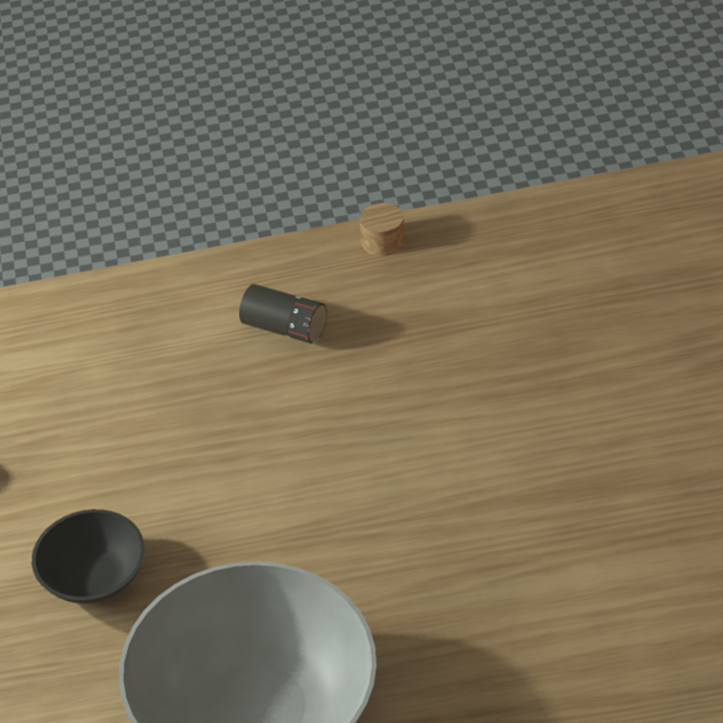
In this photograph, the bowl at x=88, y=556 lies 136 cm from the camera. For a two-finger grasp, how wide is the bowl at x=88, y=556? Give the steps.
Distance from the camera = 136.0 cm (your figure)
Edges: (32, 556), (143, 556)
Size in pixels = 143 − 32 = 111 px
Focal length ≈ 1910 px
Real size = distance from the camera × size in pixels / focal length = 136.0 × 111 / 1910 = 7.9 cm
